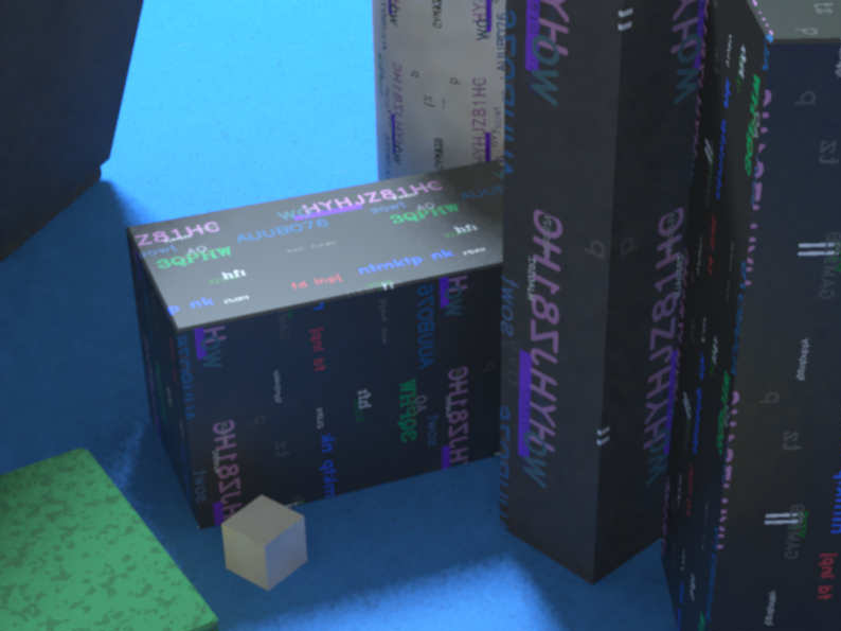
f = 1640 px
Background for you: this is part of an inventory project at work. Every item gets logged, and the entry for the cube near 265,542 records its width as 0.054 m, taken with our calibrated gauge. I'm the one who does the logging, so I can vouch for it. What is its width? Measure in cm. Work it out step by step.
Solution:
Real size ≈ 5.4 cm (given)
Answer: 5.4 cm
